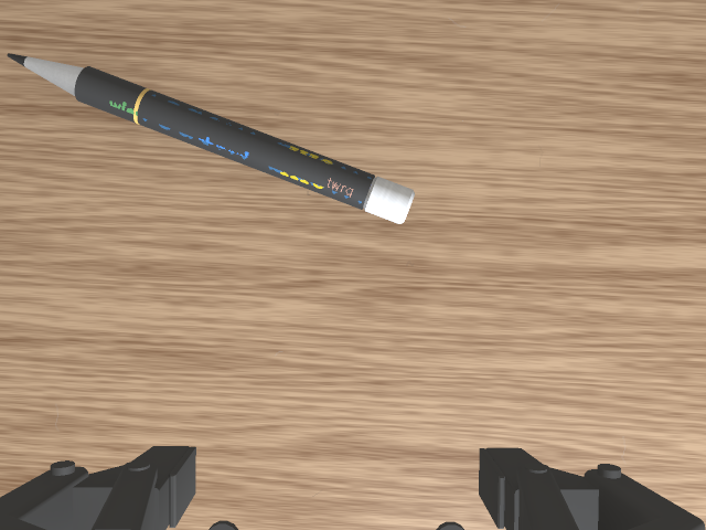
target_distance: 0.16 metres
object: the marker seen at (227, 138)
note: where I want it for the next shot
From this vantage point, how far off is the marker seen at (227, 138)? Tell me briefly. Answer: The marker seen at (227, 138) sits about 0.206 metres away.
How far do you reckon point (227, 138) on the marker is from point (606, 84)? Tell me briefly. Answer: I'd say 0.126 metres.
